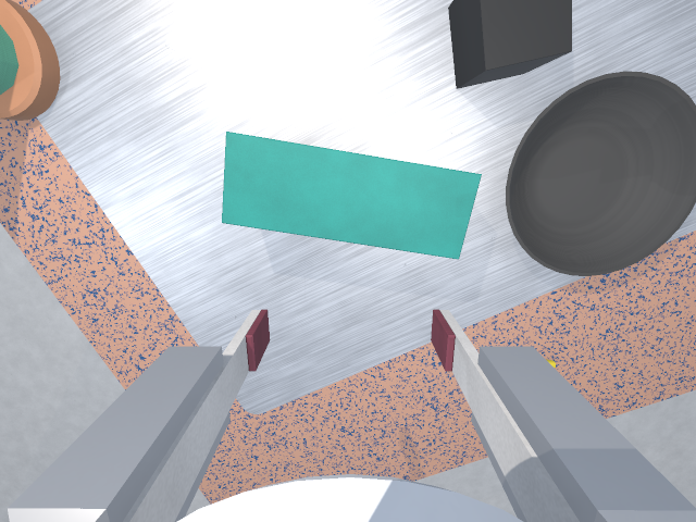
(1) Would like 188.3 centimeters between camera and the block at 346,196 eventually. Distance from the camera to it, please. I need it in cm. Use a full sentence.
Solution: The block at 346,196 has a depth from the camera of 22 centimeters.
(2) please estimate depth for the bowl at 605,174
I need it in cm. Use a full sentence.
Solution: Measured from the camera, the bowl at 605,174 is 29.3 centimeters away.
